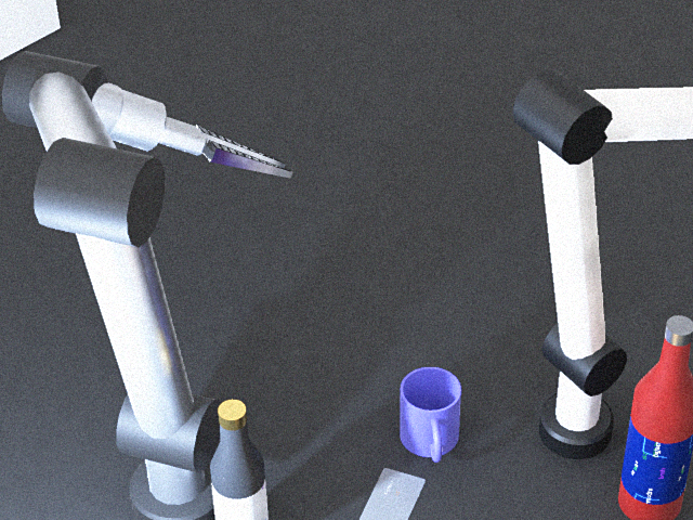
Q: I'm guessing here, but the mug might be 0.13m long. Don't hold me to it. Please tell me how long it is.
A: ~0.11m.
